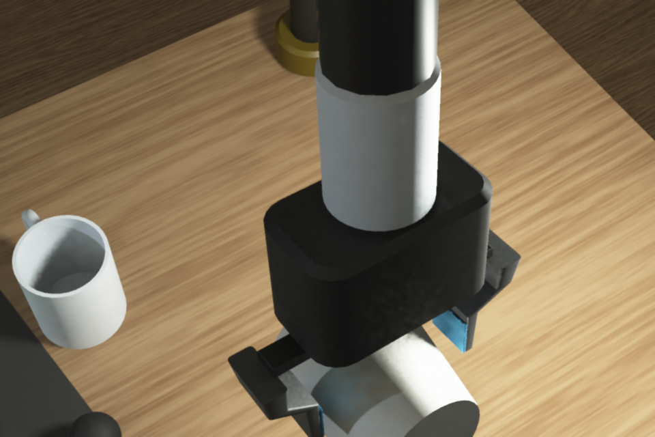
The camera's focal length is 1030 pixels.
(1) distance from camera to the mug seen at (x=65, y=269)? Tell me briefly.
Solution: 85.2 cm or so.
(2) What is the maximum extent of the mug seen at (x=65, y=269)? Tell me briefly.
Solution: Somewhere around 11 cm.
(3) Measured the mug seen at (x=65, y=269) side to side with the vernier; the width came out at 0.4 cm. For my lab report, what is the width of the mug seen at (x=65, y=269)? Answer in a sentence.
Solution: Roughly 6.9 cm. The 0.4 cm figure must have the wrong number or unit.
